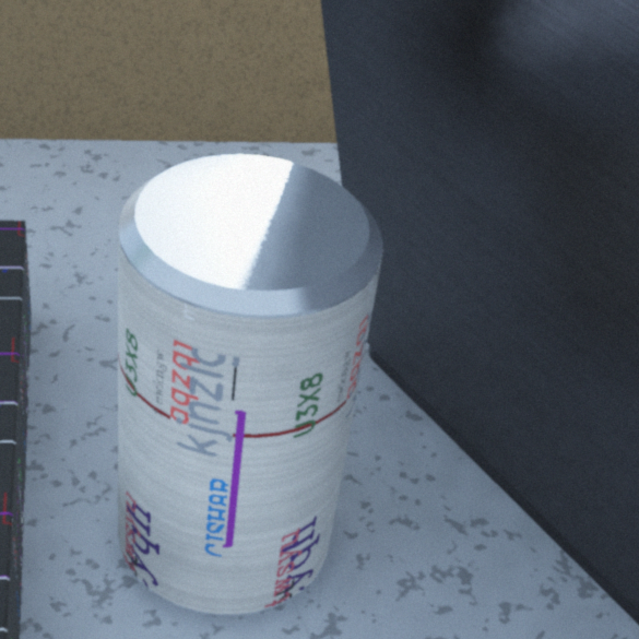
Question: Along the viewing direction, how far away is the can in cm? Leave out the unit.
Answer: 29.1

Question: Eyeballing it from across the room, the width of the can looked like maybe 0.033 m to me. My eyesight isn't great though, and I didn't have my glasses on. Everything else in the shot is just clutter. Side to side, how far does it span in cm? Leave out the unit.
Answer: 6.3

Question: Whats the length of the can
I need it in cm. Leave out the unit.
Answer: 13.2

